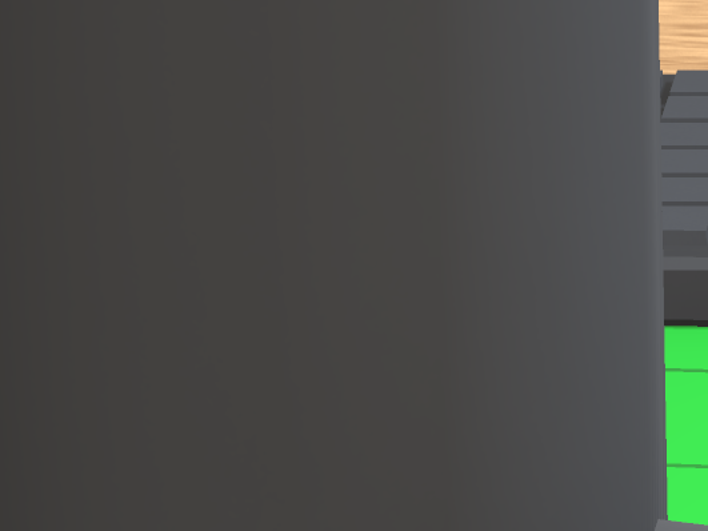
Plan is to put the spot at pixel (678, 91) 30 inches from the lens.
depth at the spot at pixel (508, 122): 24 inches
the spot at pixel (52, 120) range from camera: 24 inches
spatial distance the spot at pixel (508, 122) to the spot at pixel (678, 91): 34 inches
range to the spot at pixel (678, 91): 58 inches
